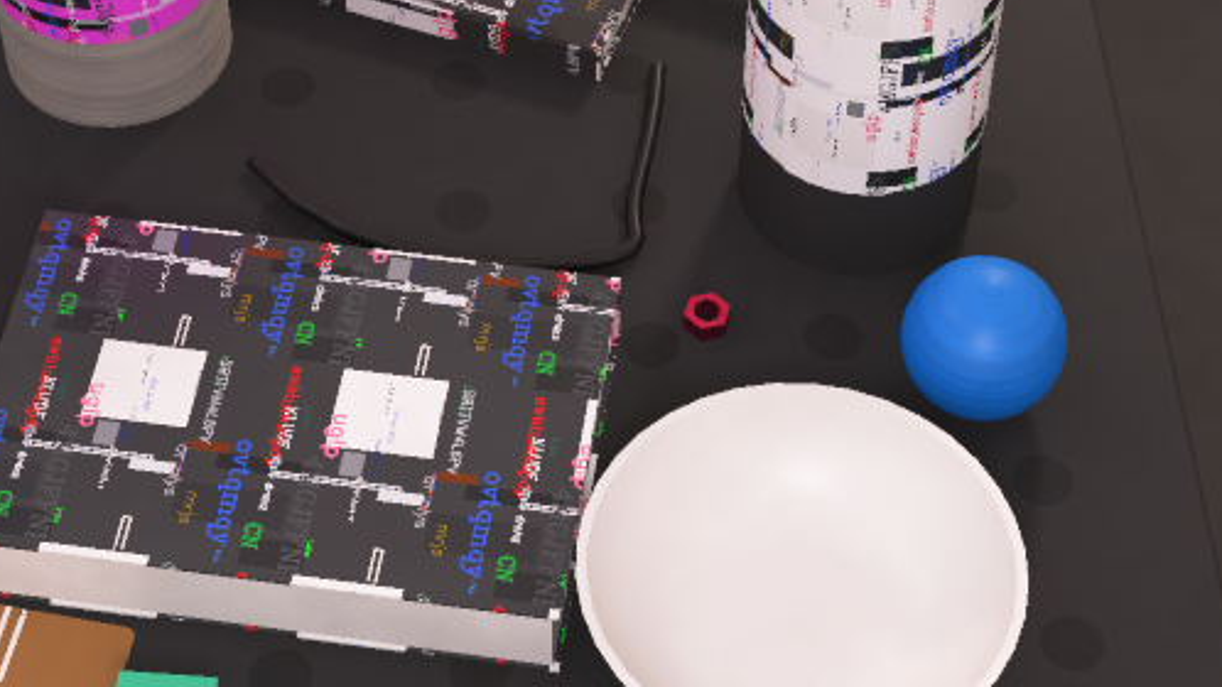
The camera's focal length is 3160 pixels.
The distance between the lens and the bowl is 921 mm.
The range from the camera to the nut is 982 mm.
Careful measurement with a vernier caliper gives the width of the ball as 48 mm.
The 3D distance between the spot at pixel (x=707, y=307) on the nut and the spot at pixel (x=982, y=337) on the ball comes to 98 mm.
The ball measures 48 mm across.
